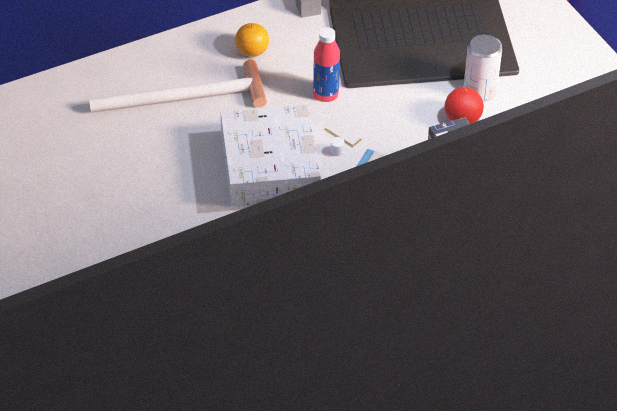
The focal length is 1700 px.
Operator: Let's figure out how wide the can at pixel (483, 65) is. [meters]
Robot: 0.06 m
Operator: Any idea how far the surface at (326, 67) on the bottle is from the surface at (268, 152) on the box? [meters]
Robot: 0.23 m
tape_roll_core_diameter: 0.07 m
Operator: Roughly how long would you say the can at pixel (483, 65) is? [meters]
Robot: 0.12 m
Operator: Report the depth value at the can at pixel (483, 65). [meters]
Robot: 3.25 m
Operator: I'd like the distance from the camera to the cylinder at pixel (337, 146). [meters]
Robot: 3.2 m
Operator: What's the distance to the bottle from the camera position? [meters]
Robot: 3.24 m
